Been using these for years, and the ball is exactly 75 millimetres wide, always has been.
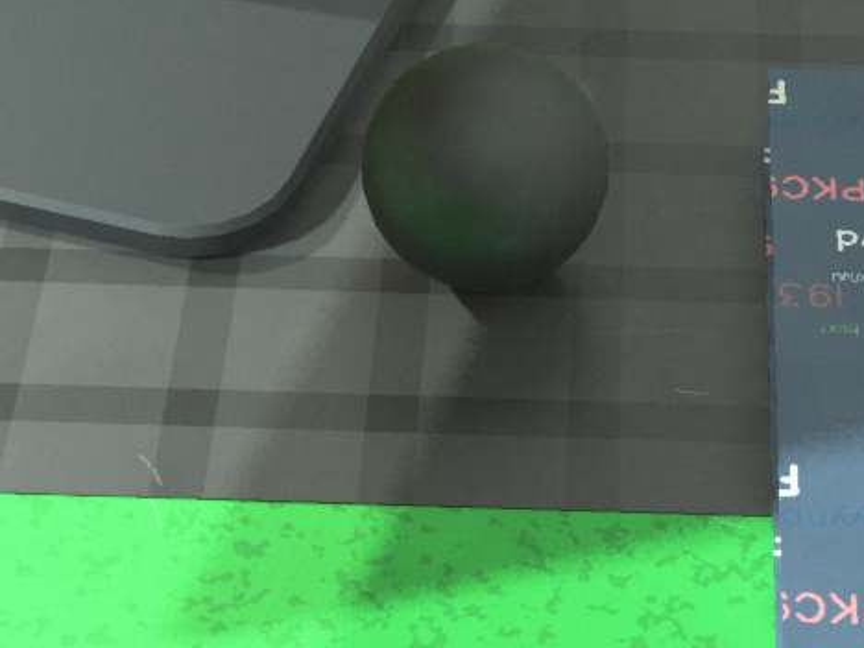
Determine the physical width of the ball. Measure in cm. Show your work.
Physical size = 7.5 cm (your figure)
Answer: 7.5 cm
